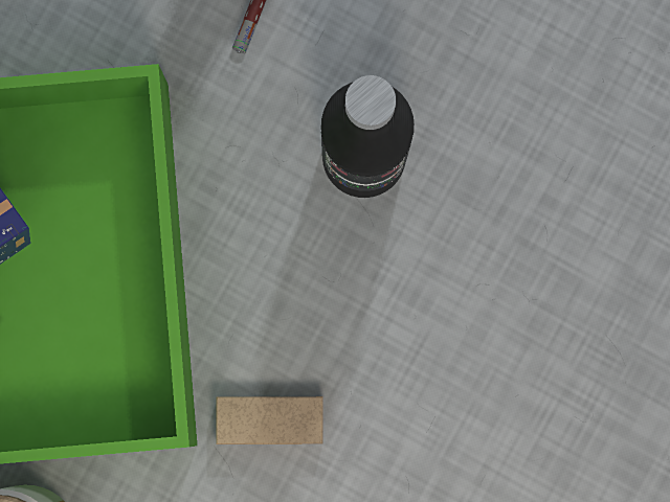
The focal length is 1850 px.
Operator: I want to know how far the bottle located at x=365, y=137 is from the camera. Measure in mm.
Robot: 1141mm
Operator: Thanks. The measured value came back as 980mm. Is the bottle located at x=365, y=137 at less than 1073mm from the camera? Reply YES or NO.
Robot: YES
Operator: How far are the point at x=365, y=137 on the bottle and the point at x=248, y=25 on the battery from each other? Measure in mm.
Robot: 191mm
